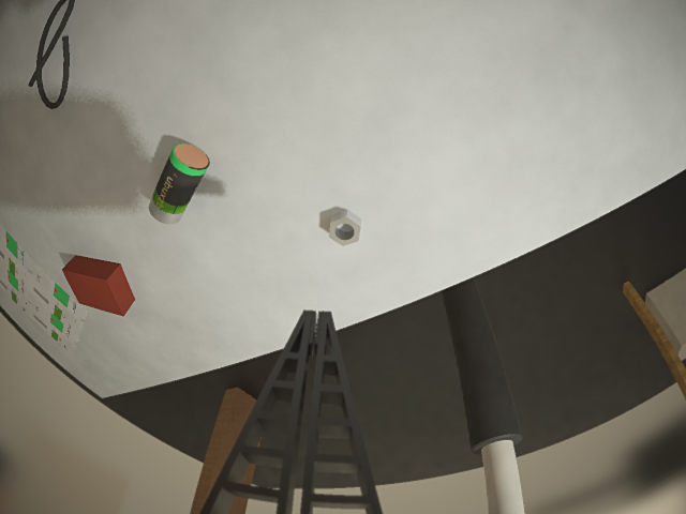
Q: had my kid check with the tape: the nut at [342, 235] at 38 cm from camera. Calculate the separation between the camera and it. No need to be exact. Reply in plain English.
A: 38 cm.
